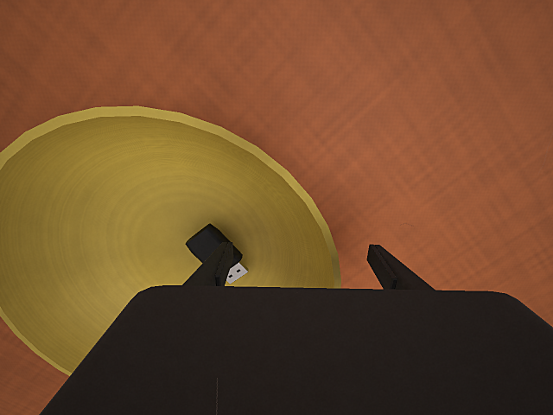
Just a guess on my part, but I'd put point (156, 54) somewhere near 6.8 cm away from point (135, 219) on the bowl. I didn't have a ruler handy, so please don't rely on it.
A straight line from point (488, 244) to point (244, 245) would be 14.6 cm long.
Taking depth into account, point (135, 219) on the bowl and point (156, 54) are 8.3 cm apart.
